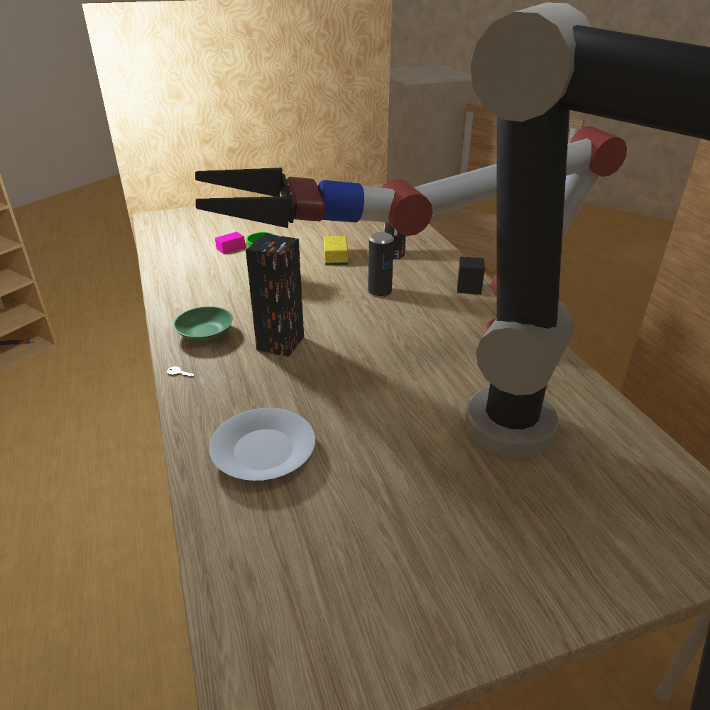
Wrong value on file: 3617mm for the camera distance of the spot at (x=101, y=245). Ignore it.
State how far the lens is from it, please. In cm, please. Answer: 318.7
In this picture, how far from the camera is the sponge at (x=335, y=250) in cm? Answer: 145.2
